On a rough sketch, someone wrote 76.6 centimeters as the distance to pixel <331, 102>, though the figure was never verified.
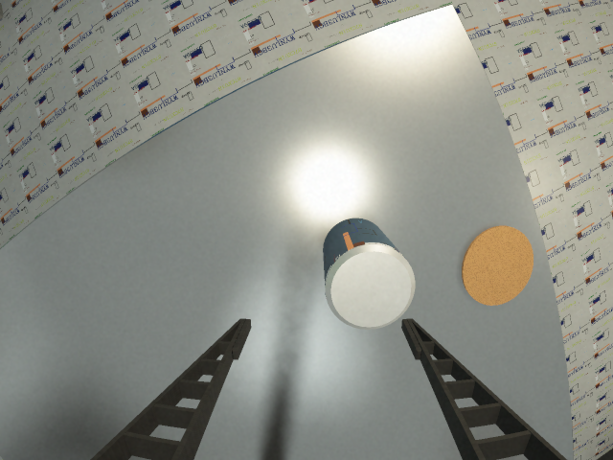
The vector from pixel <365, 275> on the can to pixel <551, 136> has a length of 101.1 centimeters.
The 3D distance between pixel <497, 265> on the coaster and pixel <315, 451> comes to 33.4 centimeters.
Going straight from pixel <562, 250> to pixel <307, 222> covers 102.6 centimeters.
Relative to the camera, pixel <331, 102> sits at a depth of 34.6 centimeters.
